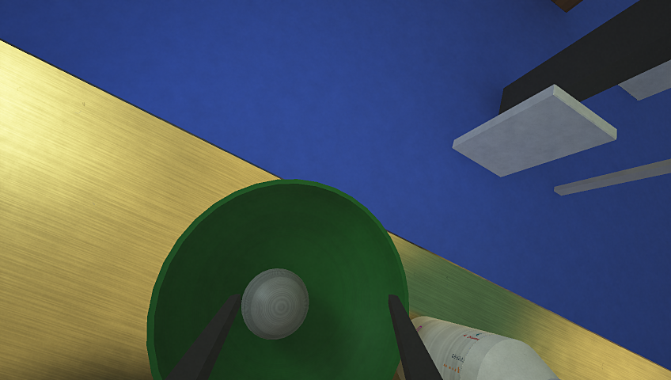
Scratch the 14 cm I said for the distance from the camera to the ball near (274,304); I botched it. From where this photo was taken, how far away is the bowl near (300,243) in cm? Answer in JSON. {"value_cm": 20.5}
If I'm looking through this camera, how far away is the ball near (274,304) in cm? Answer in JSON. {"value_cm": 15.3}
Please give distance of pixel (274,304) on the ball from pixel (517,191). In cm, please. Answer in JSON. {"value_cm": 181.3}
